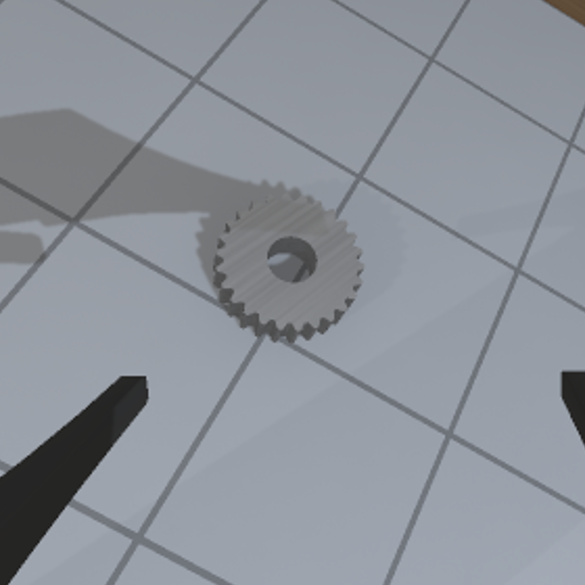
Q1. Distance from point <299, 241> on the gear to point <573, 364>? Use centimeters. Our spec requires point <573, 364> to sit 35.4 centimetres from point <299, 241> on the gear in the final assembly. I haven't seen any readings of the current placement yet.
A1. 9.1

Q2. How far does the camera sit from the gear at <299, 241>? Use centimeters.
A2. 18.9

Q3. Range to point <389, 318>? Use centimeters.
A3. 19.6

